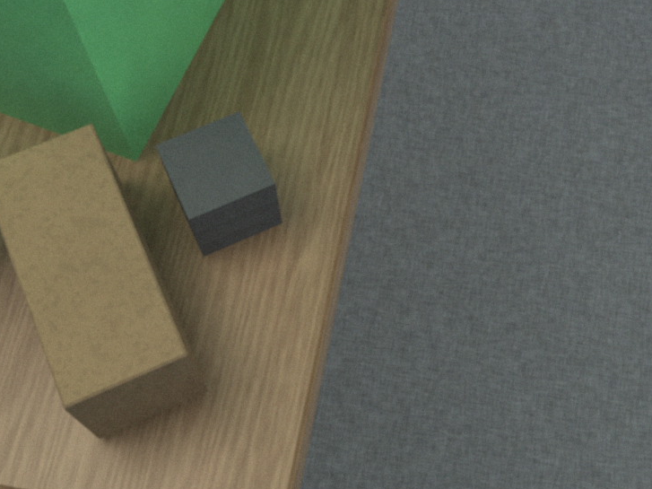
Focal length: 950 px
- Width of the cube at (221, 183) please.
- roughly 0.033 meters
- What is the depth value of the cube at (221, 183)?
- roughly 0.34 meters
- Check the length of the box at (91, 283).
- roughly 0.102 meters
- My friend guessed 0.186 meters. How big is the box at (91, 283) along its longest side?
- roughly 0.102 meters
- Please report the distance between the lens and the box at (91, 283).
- roughly 0.314 meters
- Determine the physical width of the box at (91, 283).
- roughly 0.043 meters
